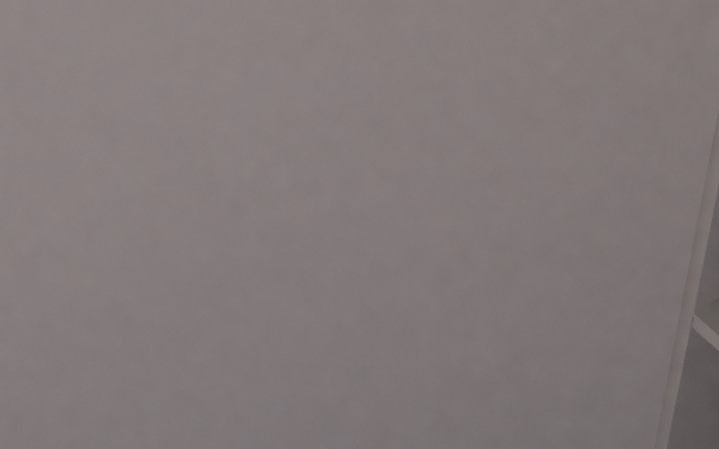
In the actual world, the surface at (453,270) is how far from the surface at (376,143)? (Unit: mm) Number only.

56

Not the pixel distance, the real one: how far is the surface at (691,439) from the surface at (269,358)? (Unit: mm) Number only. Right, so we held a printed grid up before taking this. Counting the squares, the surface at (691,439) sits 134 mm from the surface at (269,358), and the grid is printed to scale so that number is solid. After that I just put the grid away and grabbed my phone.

134

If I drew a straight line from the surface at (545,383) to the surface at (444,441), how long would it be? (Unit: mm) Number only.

38

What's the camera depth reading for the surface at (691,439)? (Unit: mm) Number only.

752

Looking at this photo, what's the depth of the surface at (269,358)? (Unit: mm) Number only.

703

